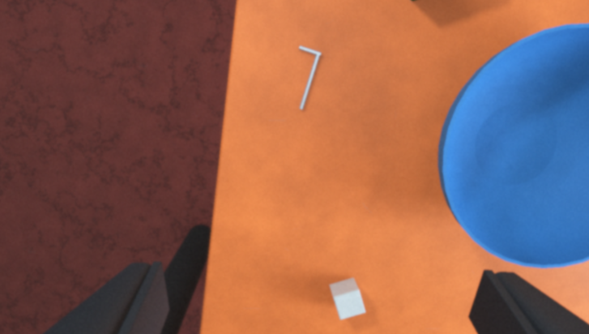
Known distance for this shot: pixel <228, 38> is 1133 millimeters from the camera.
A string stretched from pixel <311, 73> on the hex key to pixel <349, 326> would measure 264 millimeters.
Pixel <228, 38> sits 1133 millimeters from the camera.
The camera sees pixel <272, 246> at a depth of 381 millimeters.
